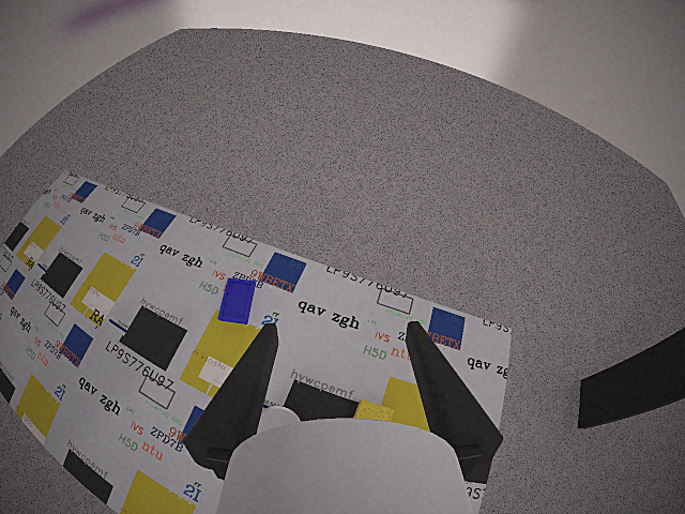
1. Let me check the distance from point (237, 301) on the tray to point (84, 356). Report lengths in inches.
15.2
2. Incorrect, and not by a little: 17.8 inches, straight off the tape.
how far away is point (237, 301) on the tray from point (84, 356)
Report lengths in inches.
17.8
